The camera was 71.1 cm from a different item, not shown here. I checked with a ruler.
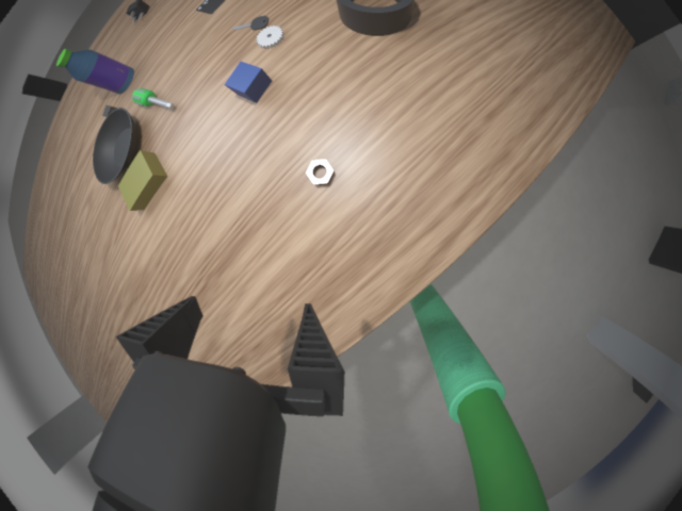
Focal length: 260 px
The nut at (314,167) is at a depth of 26.9 cm.
